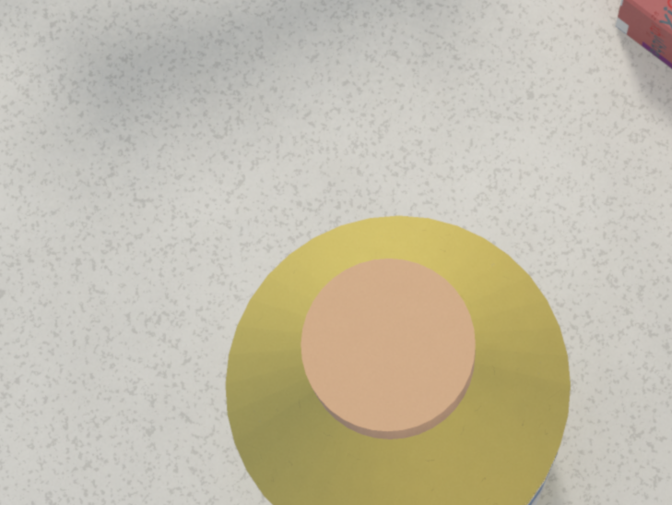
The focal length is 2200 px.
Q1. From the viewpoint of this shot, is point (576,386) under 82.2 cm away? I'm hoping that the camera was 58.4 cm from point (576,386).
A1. yes

